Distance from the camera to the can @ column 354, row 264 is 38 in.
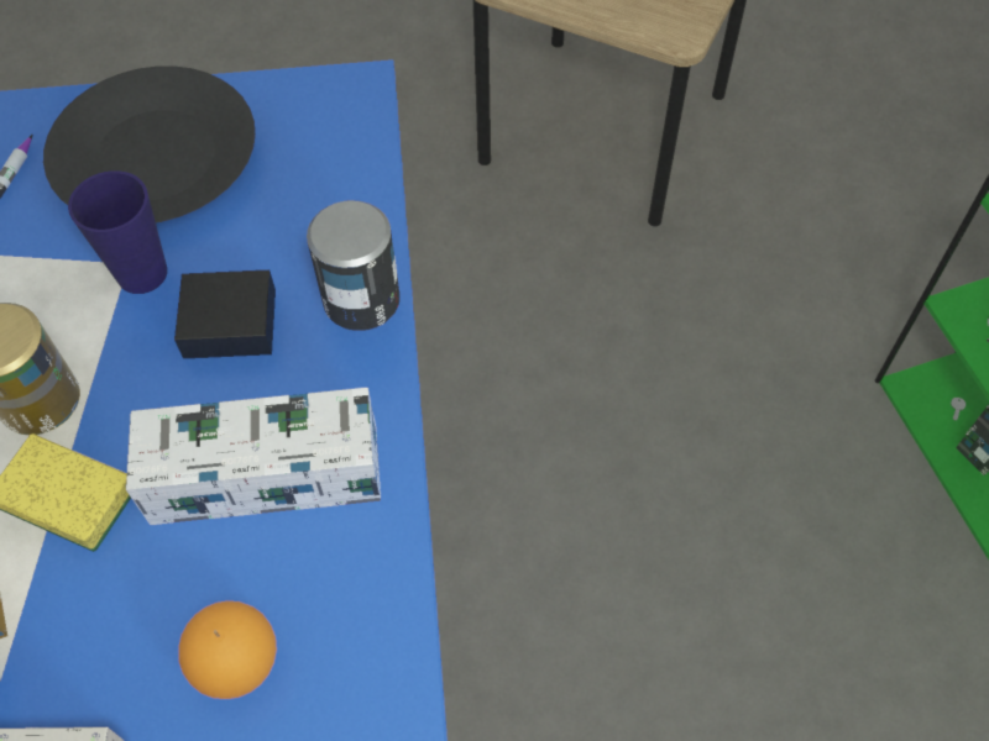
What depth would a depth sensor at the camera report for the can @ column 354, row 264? 38 in.
